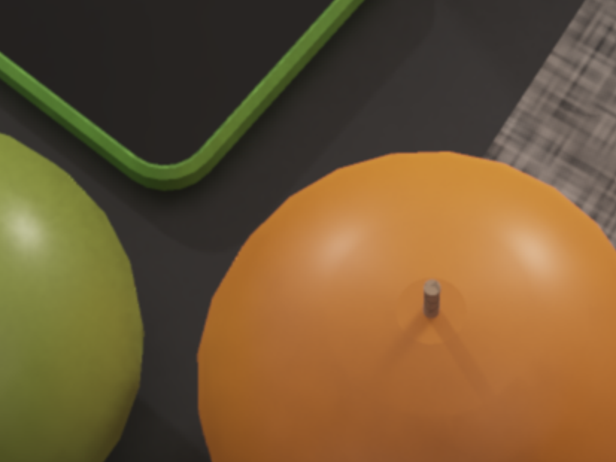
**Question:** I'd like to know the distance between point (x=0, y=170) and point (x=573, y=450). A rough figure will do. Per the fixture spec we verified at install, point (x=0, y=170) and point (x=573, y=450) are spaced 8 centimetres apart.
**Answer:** 8 centimetres

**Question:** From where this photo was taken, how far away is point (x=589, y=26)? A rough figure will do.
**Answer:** 44 centimetres

